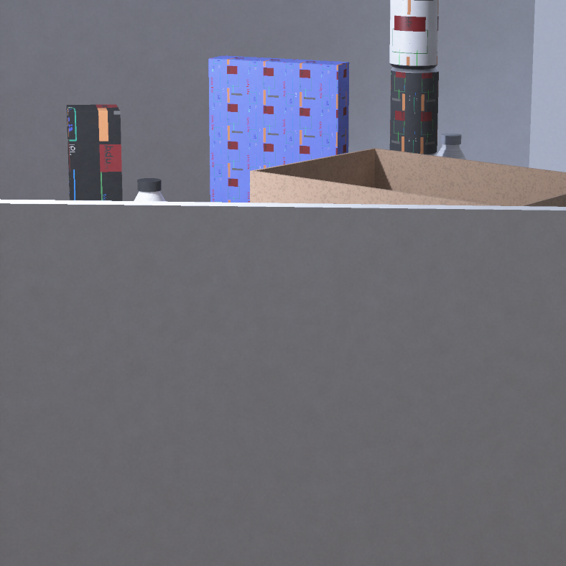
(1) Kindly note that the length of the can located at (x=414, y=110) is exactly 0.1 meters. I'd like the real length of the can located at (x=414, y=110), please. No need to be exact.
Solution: 0.1 meters
